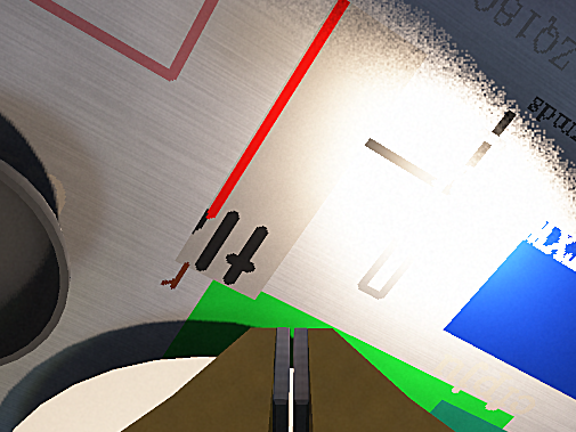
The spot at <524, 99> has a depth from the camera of 21.4 cm.
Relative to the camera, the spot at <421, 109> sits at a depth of 21.5 cm.
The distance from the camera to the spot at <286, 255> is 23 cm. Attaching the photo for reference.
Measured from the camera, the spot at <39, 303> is 21.9 cm away.
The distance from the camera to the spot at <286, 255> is 23 cm.
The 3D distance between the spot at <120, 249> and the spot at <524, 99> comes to 15.8 cm.
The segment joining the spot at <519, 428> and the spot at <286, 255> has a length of 14.5 cm.
